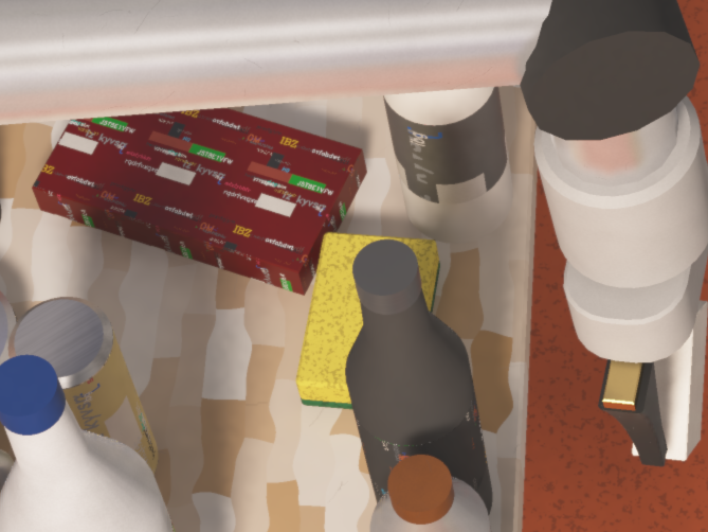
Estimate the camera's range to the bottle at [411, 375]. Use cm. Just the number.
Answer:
138.6
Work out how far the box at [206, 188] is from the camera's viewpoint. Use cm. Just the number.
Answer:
162.5
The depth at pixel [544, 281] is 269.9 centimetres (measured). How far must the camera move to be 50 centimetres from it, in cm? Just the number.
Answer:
219.9
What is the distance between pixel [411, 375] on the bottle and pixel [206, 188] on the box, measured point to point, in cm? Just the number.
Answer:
27.9
